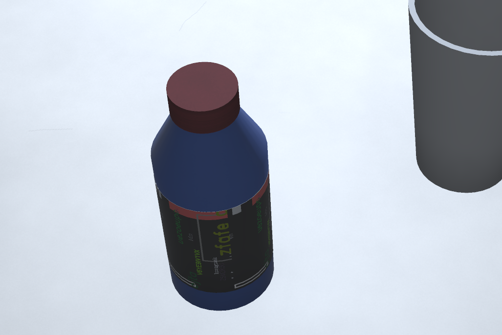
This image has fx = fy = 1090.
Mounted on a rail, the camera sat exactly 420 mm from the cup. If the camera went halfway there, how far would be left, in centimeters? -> 21 cm
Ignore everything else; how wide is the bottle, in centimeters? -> 4.1 cm
